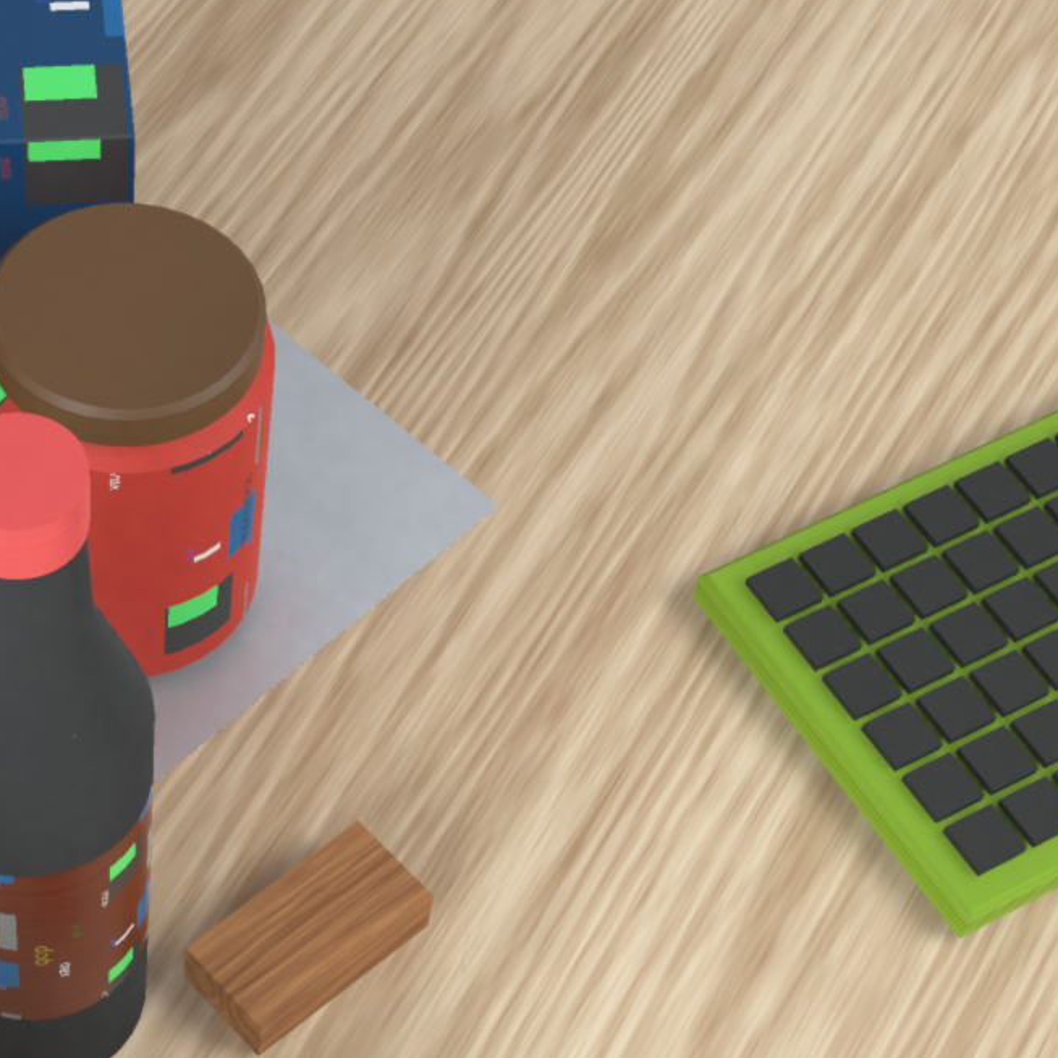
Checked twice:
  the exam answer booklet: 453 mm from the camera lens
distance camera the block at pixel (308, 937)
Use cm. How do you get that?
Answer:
True span ≈ 6.5 cm
Opposite edges: (214, 1007), (401, 863)
Apparent span = √((401 − 214)² + (1007 − 863)²) = 236 px
Focal length ≈ 2810 px
Depth = focal length × true span ÷ apparent span = 2810 × 6.5 ÷ 236 = 77.4 cm
